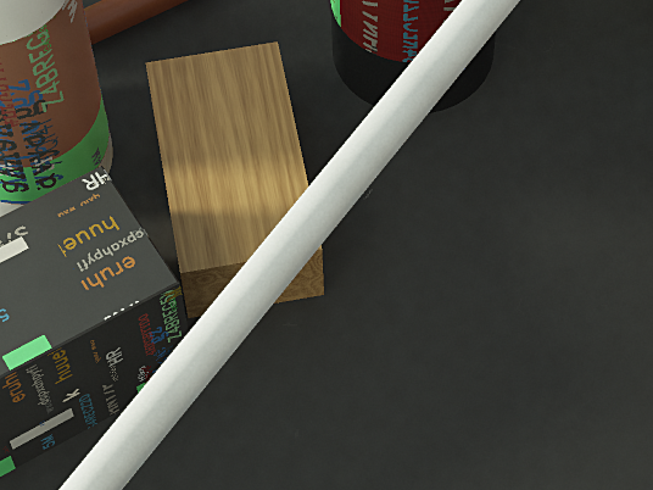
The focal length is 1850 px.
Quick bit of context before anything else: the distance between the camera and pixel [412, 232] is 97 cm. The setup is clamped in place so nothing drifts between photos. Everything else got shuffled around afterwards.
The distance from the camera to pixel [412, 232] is 97 cm.
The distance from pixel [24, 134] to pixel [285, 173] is 13.1 cm.
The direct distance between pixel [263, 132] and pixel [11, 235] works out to 15 cm.
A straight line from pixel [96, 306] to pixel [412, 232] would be 19.6 cm long.
